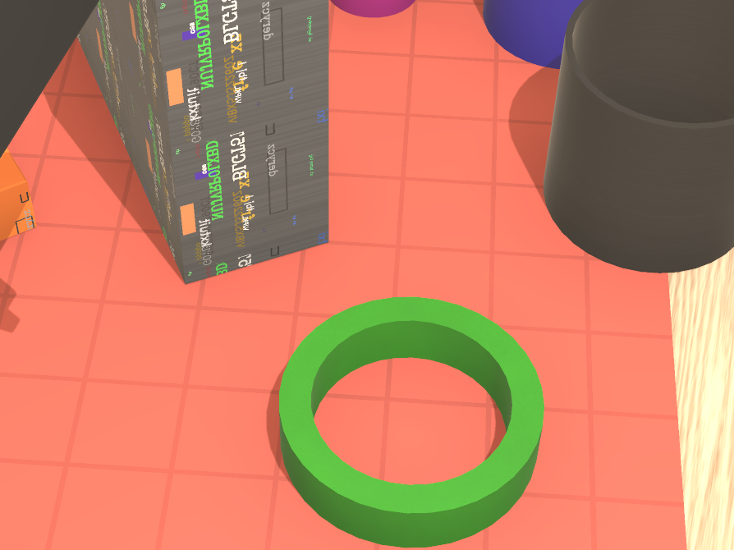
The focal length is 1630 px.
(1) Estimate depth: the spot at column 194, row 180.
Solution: 634 millimetres
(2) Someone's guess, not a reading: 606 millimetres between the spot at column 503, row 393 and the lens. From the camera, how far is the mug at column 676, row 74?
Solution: 718 millimetres
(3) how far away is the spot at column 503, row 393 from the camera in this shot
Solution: 630 millimetres
